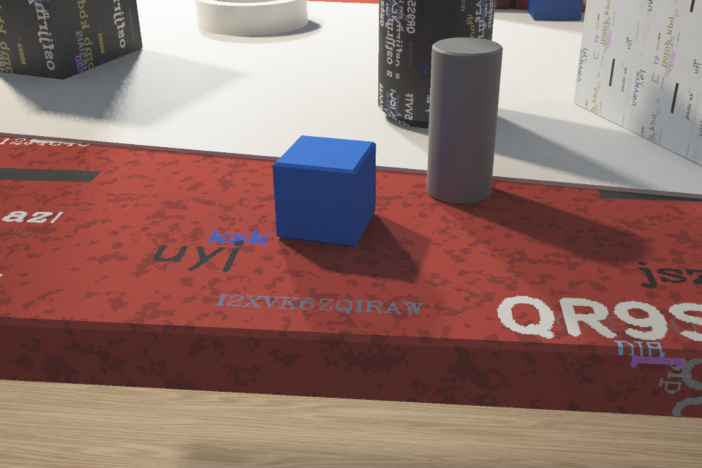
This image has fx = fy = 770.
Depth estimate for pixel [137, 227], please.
Looks like 330 mm.
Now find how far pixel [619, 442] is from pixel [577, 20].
Looks like 820 mm.
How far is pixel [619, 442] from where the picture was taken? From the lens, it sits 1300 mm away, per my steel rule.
1300 mm.
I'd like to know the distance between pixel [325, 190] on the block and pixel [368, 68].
It comes to 268 mm.
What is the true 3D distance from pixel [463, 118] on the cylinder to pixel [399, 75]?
Straight line: 103 mm.
